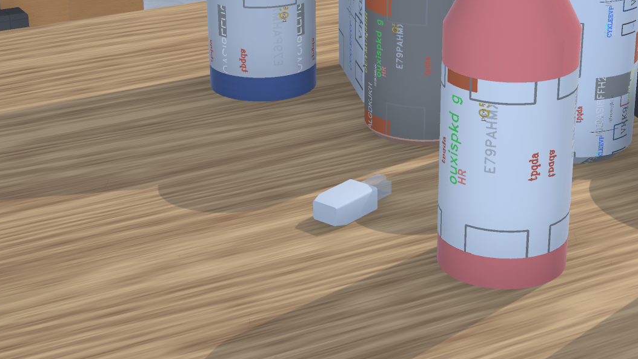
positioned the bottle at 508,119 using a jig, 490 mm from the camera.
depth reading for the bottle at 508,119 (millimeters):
490
